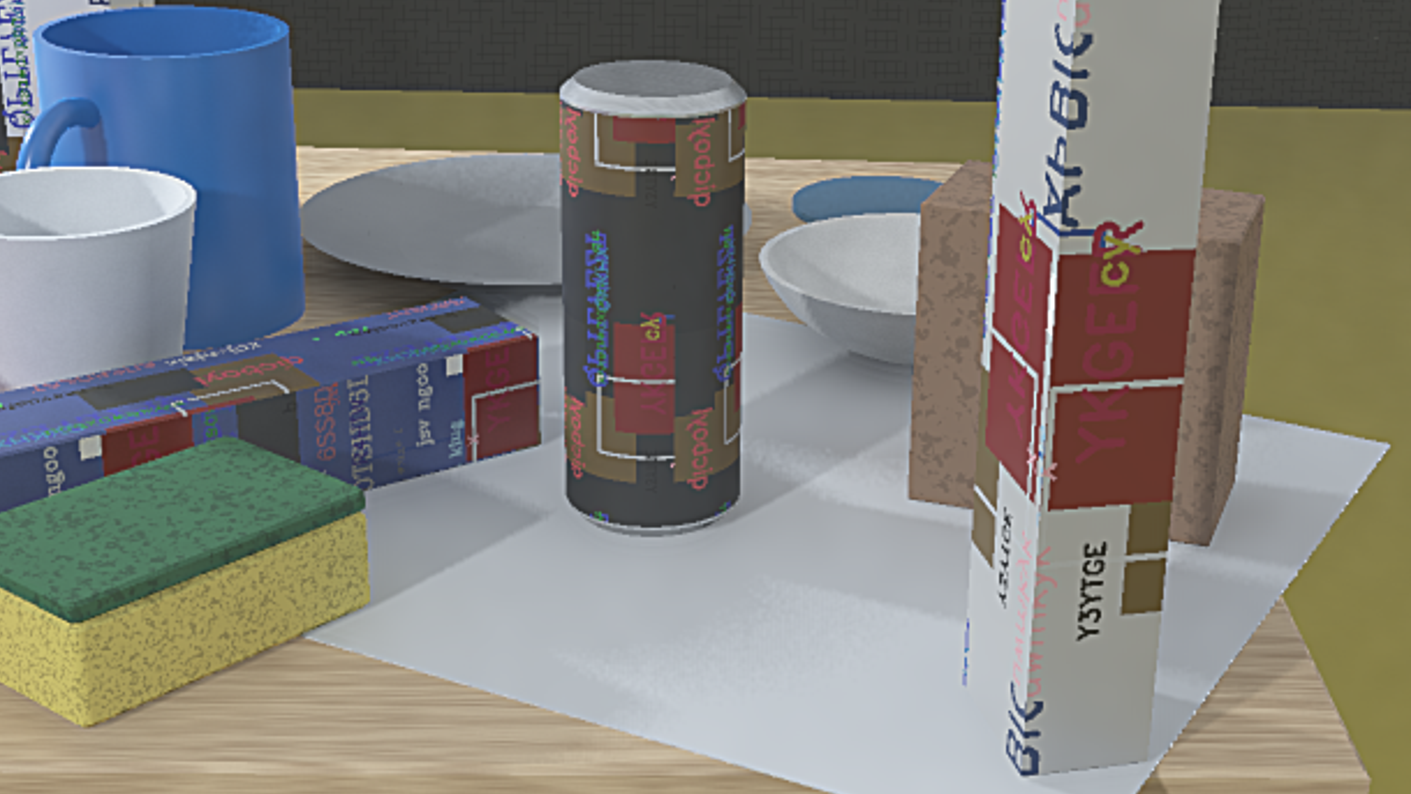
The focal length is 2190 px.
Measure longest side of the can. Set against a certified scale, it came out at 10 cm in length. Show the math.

Actual size ≈ 10.0 cm (given)
So the length is 10.0 cm.
